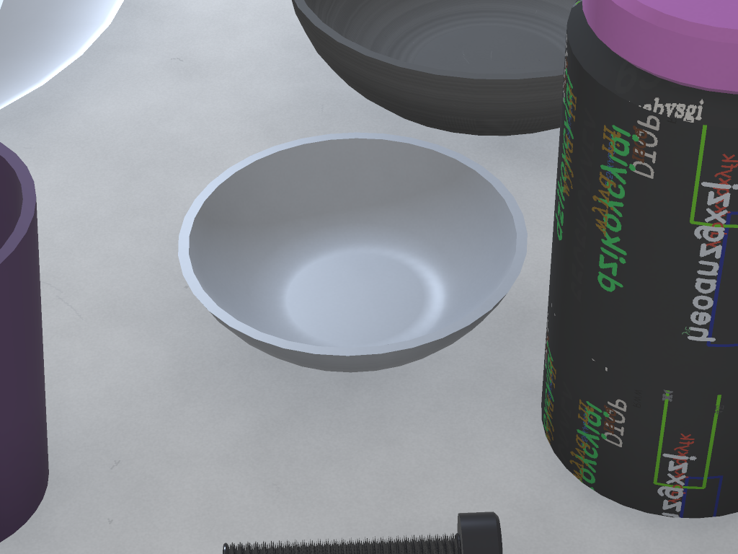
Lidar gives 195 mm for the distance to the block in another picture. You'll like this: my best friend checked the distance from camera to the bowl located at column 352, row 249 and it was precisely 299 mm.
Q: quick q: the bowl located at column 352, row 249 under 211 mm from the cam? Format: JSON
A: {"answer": false}
